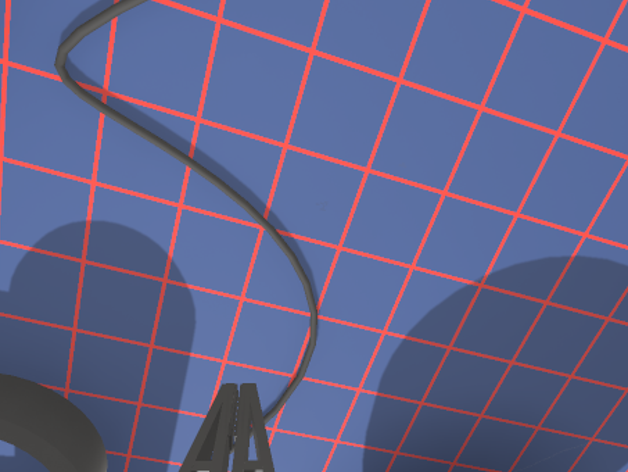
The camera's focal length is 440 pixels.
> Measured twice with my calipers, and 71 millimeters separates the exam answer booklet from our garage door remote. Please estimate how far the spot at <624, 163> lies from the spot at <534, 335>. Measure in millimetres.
Between the spot at <624, 163> and the spot at <534, 335>, the distance is 78 millimeters.
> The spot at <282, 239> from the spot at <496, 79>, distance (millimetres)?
Taking depth into account, the spot at <282, 239> and the spot at <496, 79> are 95 millimeters apart.
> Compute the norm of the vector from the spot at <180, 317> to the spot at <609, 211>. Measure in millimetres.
The spot at <180, 317> and the spot at <609, 211> are 179 millimeters apart.
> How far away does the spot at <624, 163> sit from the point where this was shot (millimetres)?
The spot at <624, 163> has a depth from the camera of 180 millimeters.
